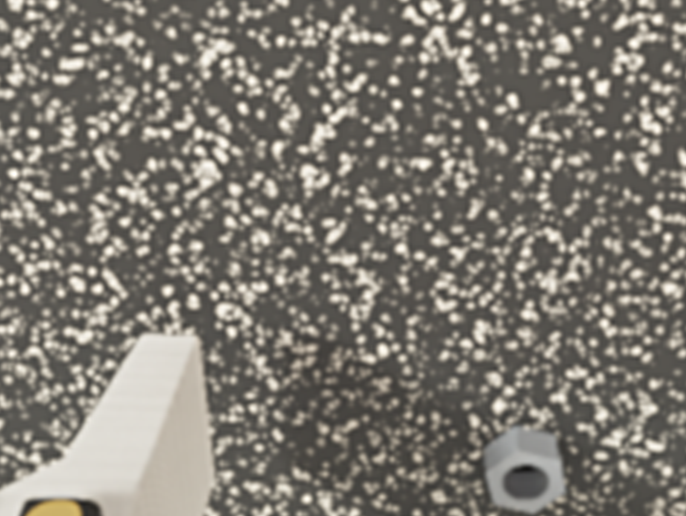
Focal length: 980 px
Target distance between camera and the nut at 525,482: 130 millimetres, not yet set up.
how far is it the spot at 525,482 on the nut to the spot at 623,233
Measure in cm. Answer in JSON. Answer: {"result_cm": 4}
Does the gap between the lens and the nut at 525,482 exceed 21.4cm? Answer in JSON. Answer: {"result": false}
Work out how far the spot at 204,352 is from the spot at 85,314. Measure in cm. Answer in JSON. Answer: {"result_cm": 1.5}
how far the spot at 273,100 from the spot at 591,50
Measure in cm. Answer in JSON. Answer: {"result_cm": 3.6}
